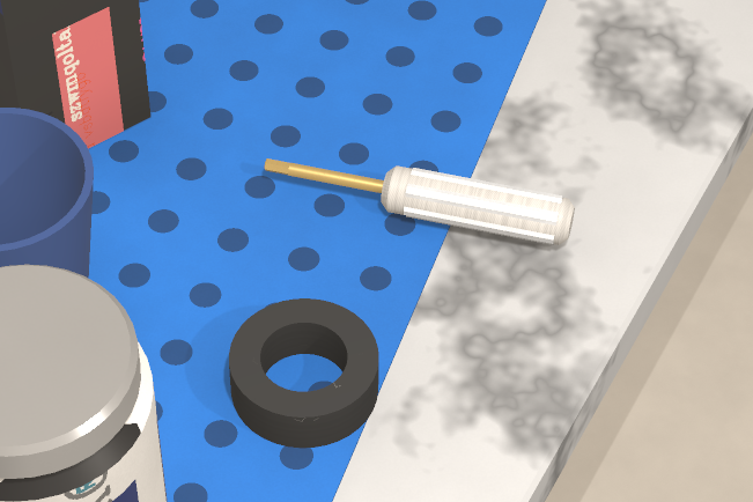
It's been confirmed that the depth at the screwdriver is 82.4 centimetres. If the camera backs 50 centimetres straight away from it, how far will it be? 132.4 centimetres
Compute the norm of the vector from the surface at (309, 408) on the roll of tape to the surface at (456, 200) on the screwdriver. 11.5 centimetres
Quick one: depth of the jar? 60.6 centimetres
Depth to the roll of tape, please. 76.3 centimetres
